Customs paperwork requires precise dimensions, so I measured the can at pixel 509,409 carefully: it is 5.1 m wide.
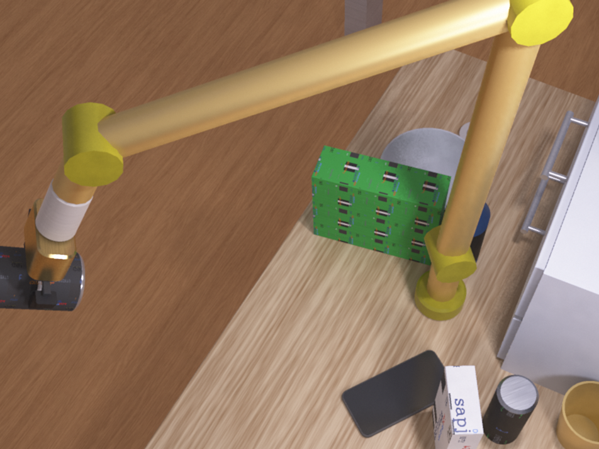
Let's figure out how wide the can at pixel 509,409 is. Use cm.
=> About 5.1cm, going by the photo. Is 5.1 m a typo?
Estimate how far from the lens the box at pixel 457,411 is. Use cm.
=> About 99cm.
